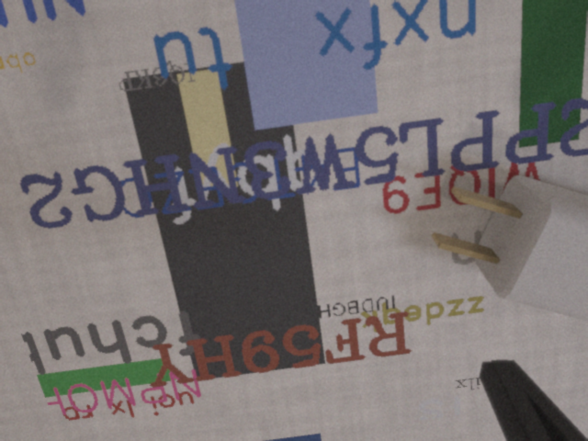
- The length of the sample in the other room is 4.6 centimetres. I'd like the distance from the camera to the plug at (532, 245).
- About 13.2 centimetres
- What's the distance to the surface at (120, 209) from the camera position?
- About 14.9 centimetres
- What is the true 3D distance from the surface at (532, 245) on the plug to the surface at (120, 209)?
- About 10.1 centimetres
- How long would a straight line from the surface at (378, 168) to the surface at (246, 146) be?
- About 3.4 centimetres
